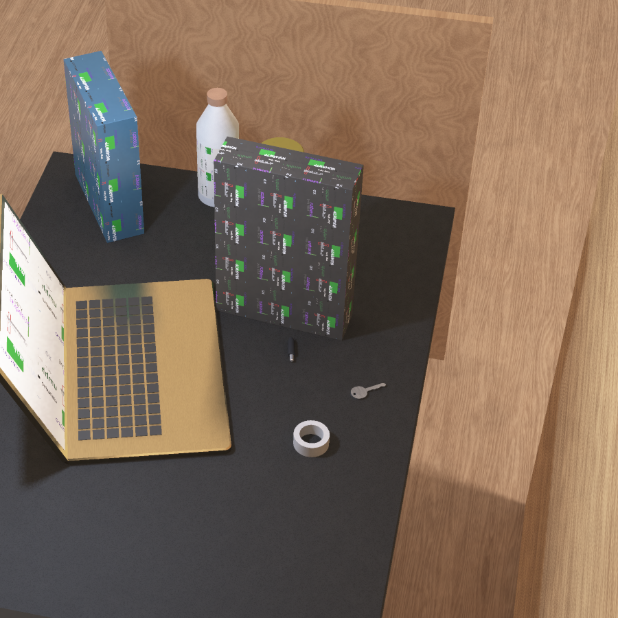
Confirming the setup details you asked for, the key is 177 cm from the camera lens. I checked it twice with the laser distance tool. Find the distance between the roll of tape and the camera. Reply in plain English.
172 cm.
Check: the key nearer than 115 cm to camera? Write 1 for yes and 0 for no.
0
